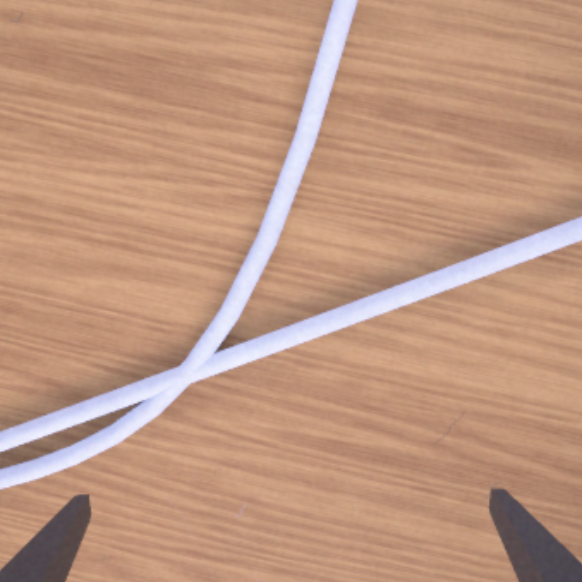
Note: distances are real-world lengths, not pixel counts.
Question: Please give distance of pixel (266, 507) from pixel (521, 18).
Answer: 0.18 meters

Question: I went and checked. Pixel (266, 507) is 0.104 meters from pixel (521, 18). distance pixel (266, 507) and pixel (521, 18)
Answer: 0.104 meters

